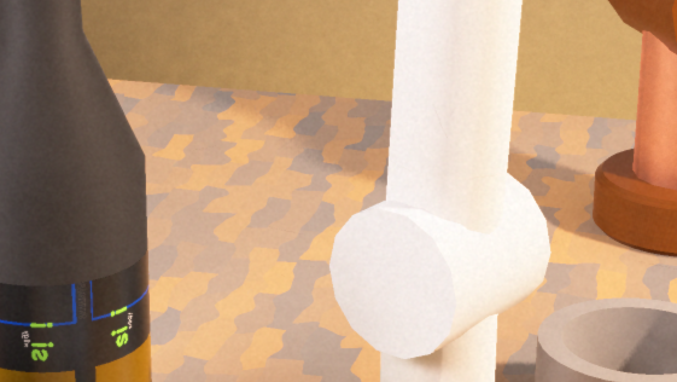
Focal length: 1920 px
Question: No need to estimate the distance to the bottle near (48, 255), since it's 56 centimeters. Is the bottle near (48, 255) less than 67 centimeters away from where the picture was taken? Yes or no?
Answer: yes

